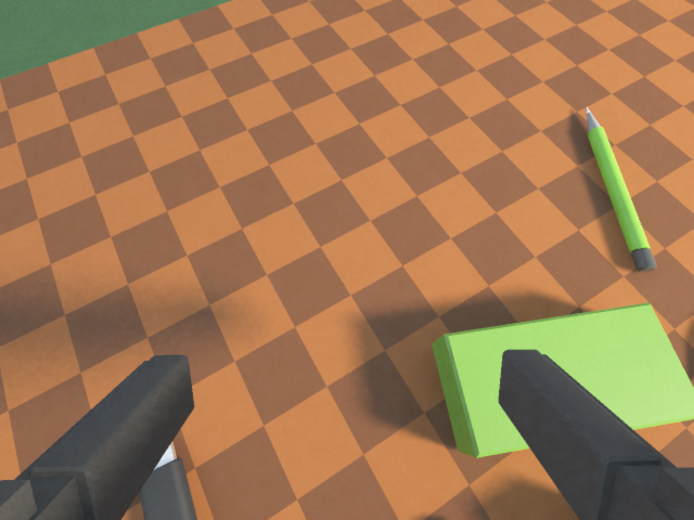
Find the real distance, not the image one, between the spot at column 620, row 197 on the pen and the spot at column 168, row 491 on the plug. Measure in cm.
Approximately 26 centimetres

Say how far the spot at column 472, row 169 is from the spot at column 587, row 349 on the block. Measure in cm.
Approximately 11.5 centimetres

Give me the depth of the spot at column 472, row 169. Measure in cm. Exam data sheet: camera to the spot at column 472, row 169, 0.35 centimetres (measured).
That 0.35 centimetres doesn't fit this picture. I'd estimate 21 centimetres.

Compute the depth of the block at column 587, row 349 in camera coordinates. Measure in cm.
Approximately 14.3 centimetres

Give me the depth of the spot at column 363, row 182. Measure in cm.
Approximately 20.6 centimetres

